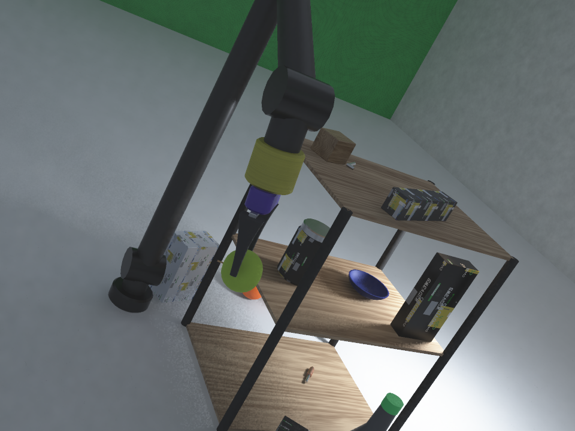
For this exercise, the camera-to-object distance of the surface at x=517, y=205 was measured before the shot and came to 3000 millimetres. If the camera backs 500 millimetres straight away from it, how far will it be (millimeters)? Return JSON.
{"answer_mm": 3500}

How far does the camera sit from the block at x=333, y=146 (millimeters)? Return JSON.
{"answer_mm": 966}

